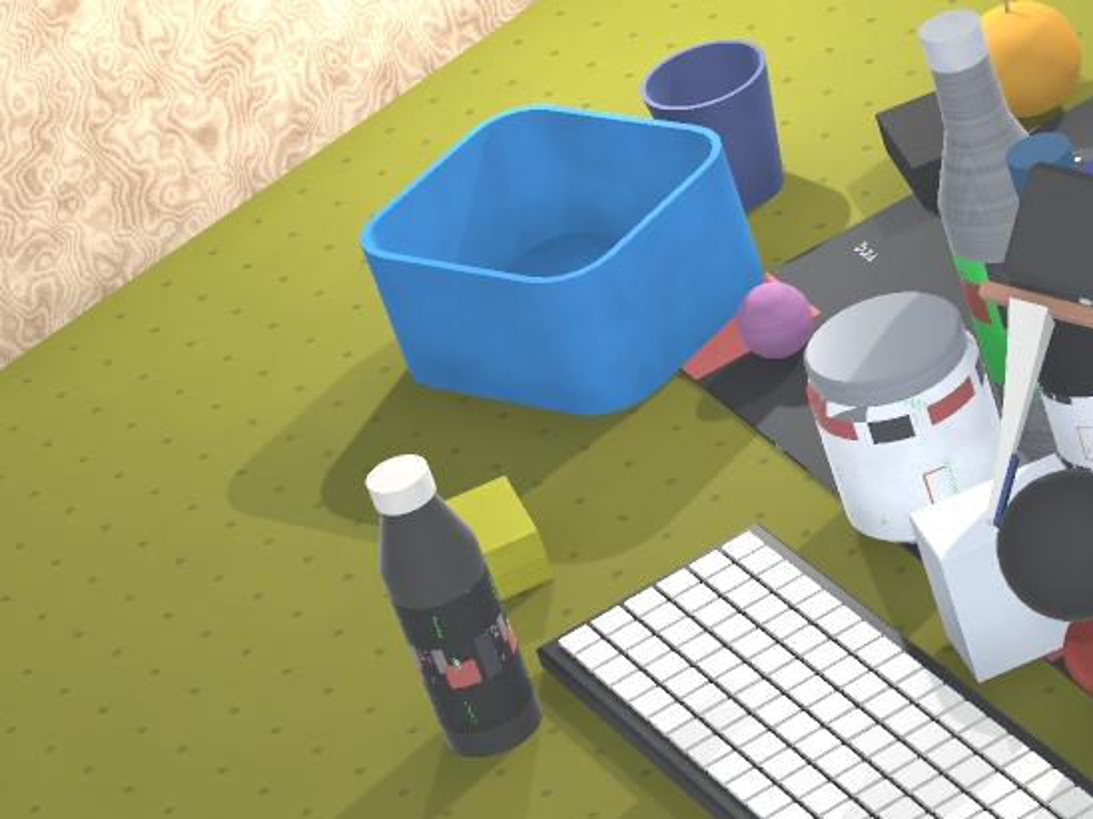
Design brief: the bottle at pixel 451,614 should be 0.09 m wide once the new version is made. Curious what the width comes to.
Maybe 0.05 m.
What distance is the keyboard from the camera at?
It's roughly 2.29 m from the lens.
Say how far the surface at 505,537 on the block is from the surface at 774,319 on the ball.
Around 0.2 m, point to point.
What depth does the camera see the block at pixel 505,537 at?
Estimated at 2.5 m.
